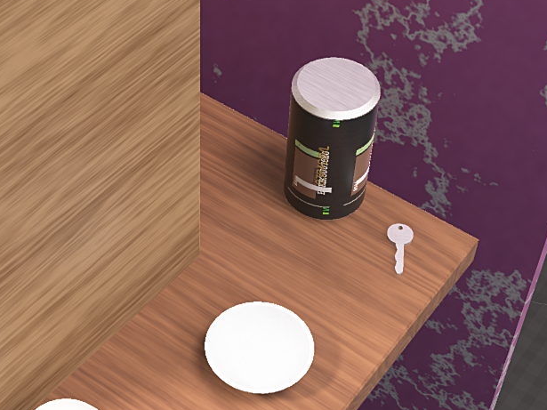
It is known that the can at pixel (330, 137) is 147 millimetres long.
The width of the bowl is 87 millimetres.
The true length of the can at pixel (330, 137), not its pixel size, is 147 millimetres.
